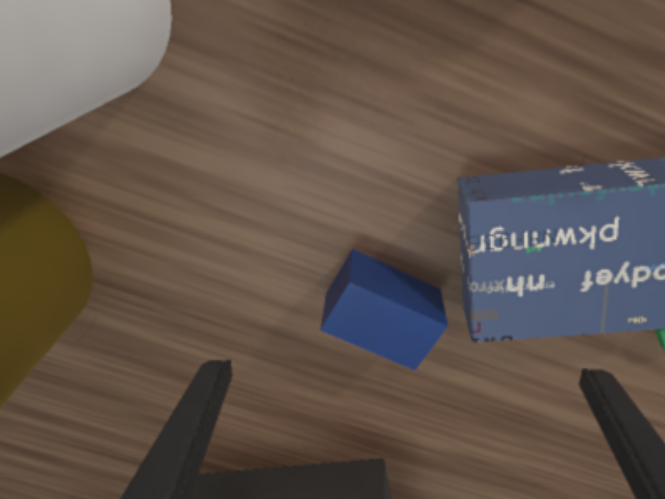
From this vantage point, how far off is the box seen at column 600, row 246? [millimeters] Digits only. 179
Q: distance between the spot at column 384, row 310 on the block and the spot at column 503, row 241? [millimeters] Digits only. 52
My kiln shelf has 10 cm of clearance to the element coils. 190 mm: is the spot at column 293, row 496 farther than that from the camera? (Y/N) Y
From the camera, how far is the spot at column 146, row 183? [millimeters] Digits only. 208
